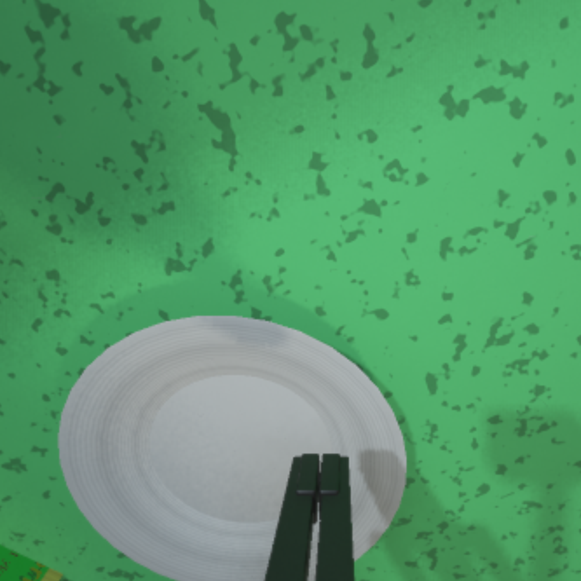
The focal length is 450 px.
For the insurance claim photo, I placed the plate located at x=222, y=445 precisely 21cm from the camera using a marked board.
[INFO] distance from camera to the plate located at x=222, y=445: 21cm.
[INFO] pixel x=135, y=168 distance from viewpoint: 17.6cm.
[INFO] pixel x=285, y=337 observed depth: 17.5cm.
